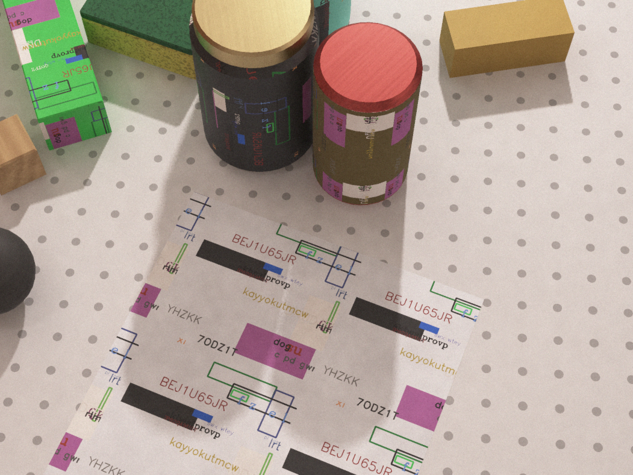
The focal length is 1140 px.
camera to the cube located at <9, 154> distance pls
Roughly 0.753m.
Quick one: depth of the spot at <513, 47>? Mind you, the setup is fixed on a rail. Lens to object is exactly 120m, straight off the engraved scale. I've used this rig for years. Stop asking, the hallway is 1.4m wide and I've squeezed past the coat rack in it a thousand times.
I think there's been a mix-up: it looks like 0.804m, not 120m.
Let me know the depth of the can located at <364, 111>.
I'd say 0.67m.
